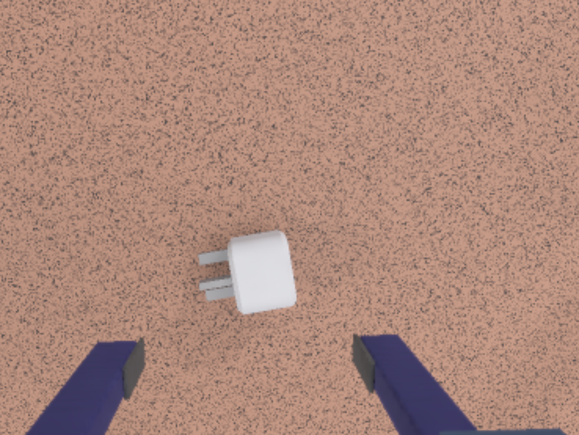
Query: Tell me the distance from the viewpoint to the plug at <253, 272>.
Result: 24 cm or so.
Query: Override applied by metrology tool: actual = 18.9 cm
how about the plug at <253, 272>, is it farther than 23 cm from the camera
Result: No.
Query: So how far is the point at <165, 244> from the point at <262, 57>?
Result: 9.5 cm
